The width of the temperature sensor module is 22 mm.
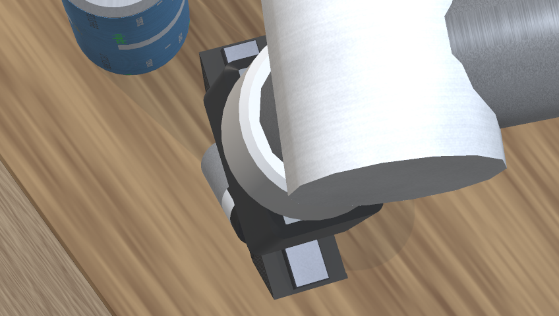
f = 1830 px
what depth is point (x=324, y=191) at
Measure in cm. ~59 cm
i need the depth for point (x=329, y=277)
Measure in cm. ~76.3 cm
